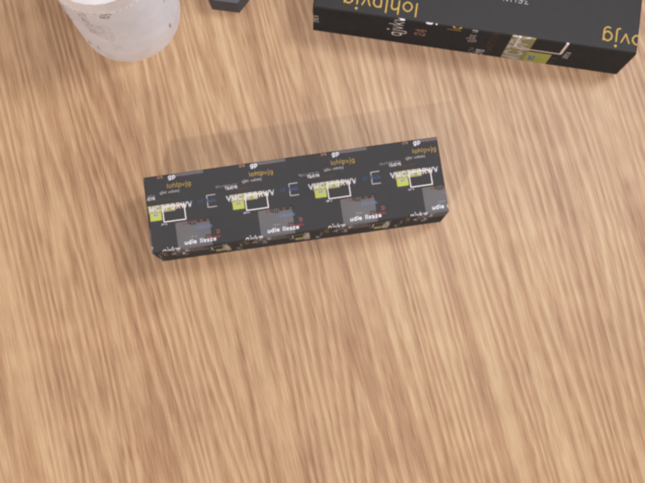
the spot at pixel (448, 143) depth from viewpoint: 631 mm
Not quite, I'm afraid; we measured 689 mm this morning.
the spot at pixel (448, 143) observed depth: 689 mm
